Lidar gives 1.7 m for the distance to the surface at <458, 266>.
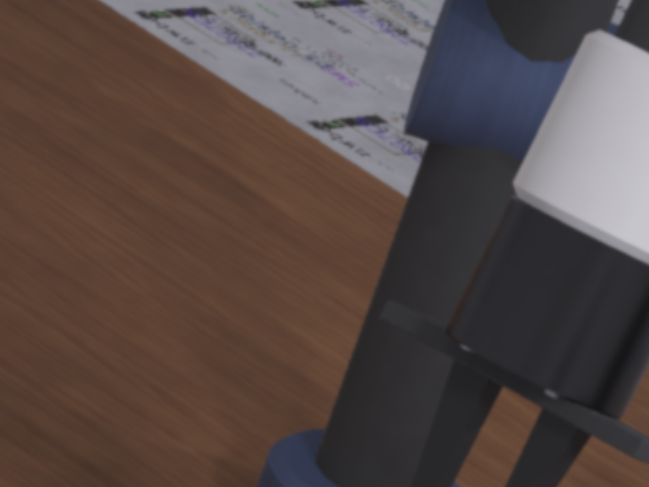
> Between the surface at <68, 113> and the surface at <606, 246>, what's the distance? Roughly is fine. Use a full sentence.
As the crow flies, the surface at <68, 113> to the surface at <606, 246> is 0.7 m.
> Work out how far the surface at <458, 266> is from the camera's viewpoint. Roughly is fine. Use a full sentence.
Along the camera's viewing axis, the surface at <458, 266> is 1.7 m out.
